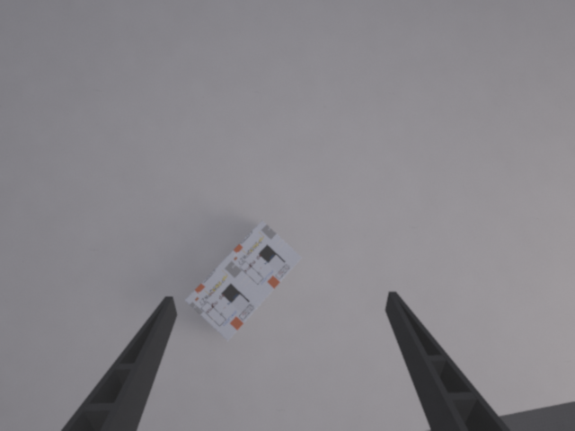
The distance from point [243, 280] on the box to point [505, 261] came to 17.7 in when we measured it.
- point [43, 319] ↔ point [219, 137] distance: 13.6 in
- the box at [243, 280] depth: 15.8 in
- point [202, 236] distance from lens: 17.5 in
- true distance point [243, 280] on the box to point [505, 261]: 17.7 in
